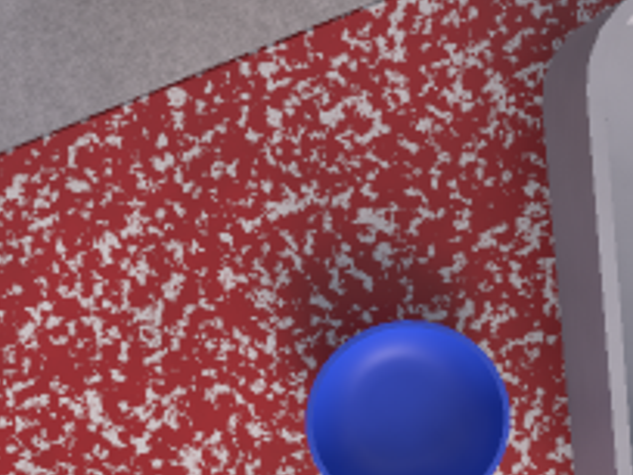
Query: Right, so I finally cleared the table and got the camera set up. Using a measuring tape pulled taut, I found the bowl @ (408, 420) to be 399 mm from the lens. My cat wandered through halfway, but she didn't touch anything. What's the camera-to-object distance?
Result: 399 mm.
